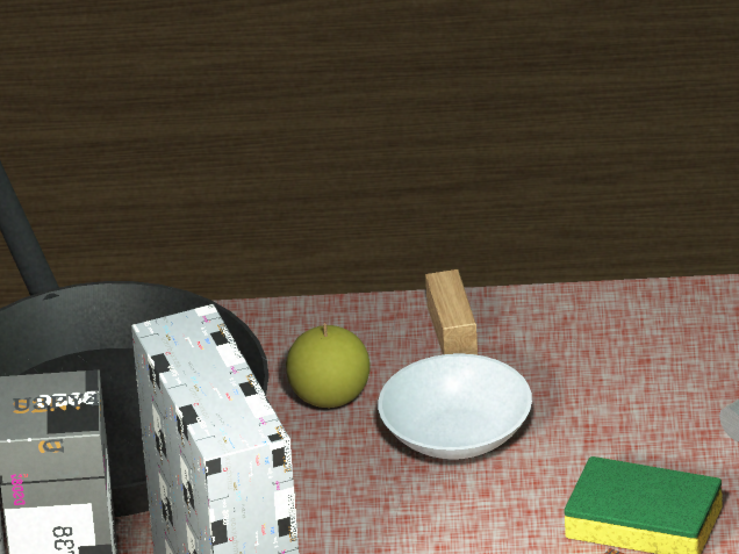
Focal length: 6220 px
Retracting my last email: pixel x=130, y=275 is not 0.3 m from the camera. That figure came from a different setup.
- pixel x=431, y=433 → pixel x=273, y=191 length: 1.56 m
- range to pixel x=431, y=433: 4.43 m
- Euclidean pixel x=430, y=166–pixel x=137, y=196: 0.28 m
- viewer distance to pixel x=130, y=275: 5.88 m
